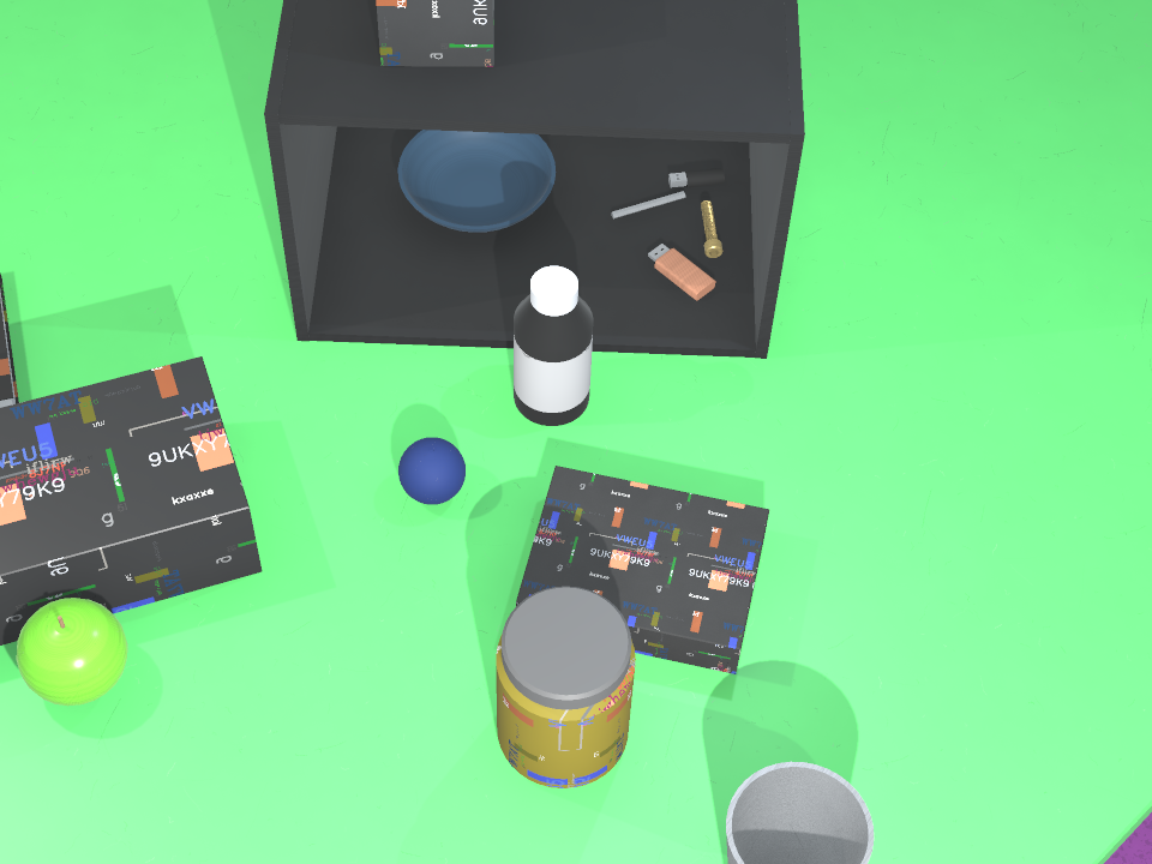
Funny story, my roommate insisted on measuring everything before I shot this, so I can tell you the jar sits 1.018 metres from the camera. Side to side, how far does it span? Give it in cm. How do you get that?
Distance = 101.8 cm (your figure)
Edges: (497, 687), (633, 687)
Apparent span = 633 - 497 = 136 px
Focal length: about 1950 px
Physical span = distance * apparent span / focal length = 101.8 * 136 / 1950 = 7.1 cm
